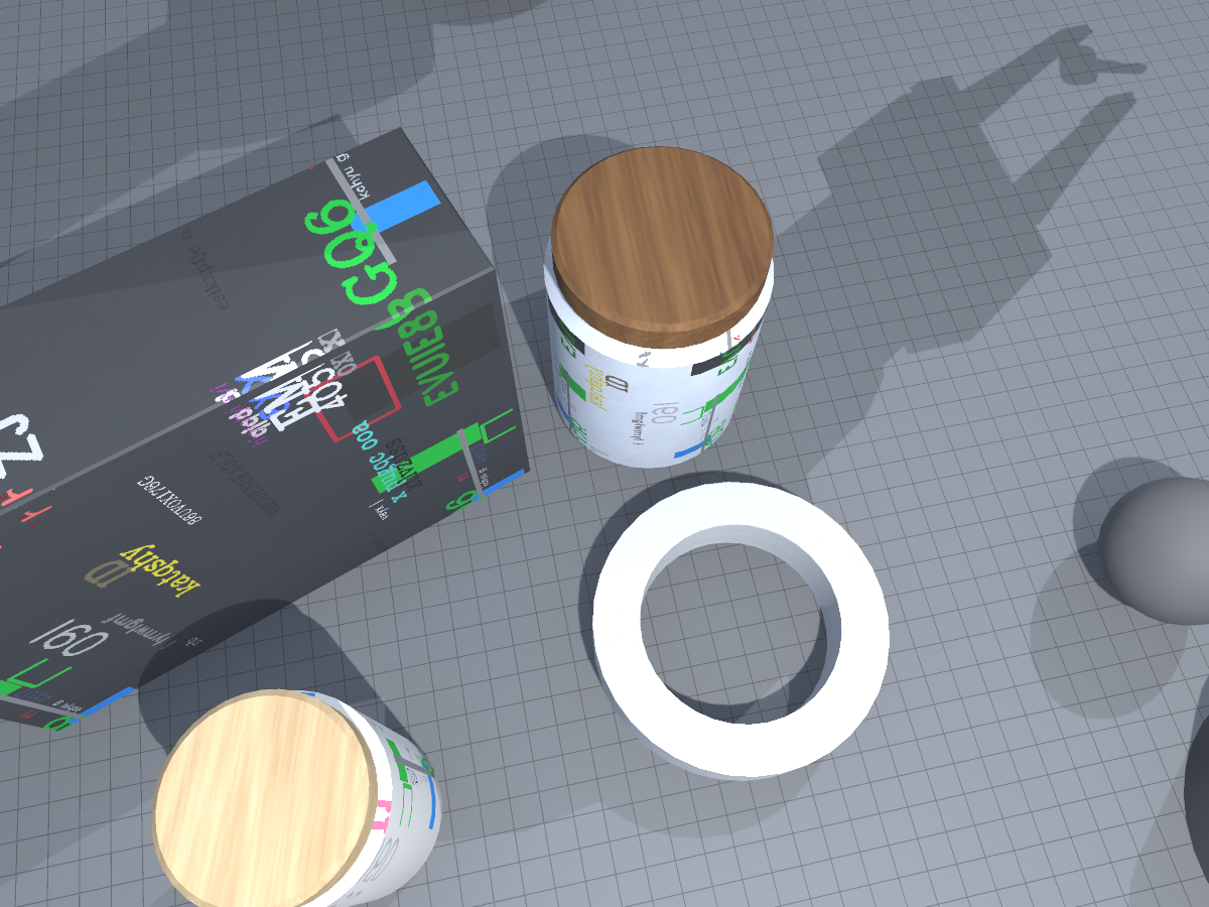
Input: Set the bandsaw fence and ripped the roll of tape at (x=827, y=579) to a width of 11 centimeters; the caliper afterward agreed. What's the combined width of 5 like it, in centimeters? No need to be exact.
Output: 55
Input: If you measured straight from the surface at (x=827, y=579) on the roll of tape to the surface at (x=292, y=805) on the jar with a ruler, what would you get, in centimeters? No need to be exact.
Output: 20
